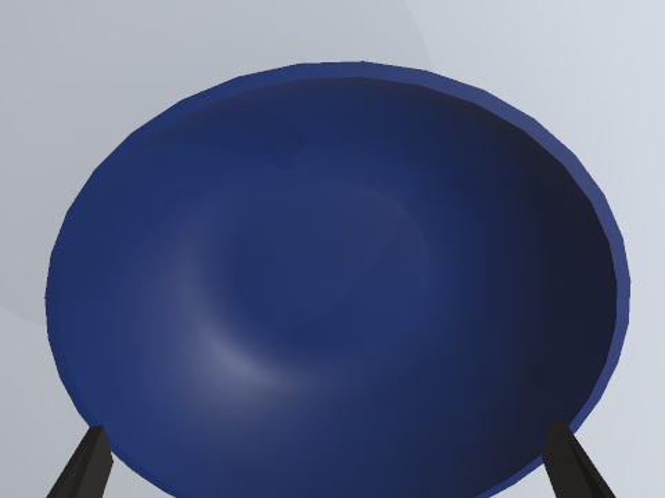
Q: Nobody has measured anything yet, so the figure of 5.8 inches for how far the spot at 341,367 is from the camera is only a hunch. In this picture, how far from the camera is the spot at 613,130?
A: Approximately 6.8 inches
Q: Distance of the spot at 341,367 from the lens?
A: Approximately 8 inches
